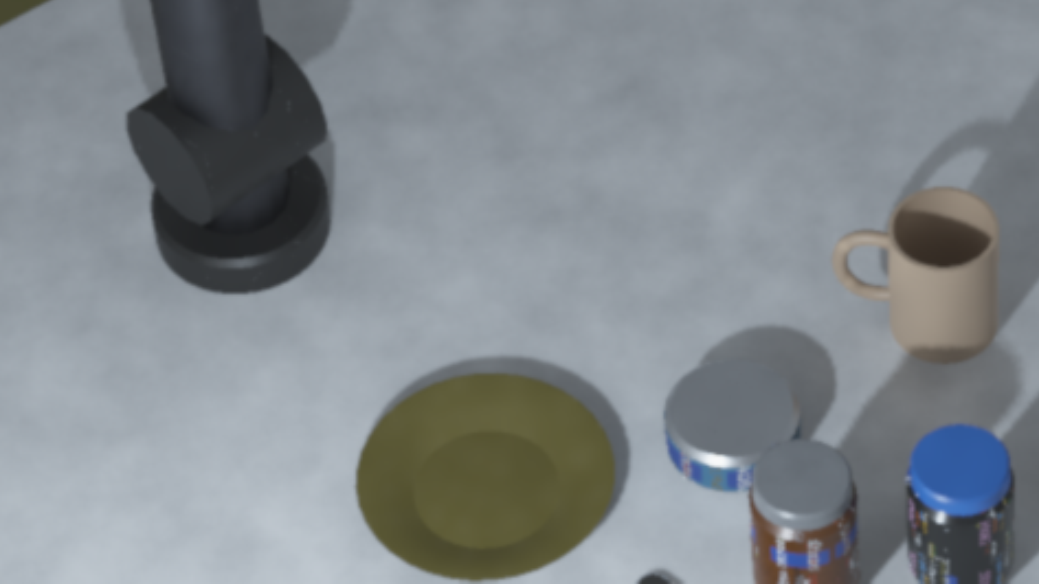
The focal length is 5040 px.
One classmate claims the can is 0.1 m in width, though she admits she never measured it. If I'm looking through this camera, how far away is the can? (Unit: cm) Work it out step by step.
Real size ≈ 8.9 cm
Opposite edges: (679, 470), (777, 372)
Size in the image = √((777 − 679)² + (470 − 372)²) = 139 px
Distance from the camera = focal length × real size / size in the image = 5040 × 8.9 / 139 = 322.7 cm
